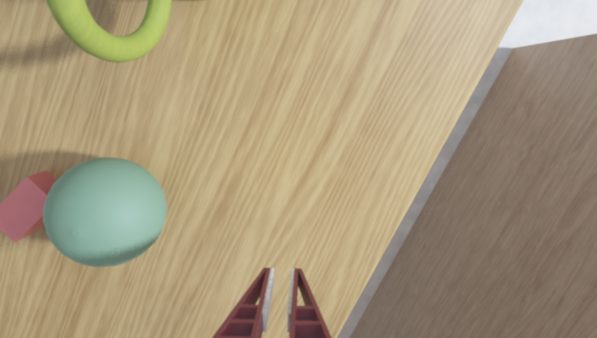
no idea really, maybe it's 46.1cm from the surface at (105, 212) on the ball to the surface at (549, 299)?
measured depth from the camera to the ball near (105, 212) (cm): 16.3
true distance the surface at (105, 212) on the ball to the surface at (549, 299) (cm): 59.3
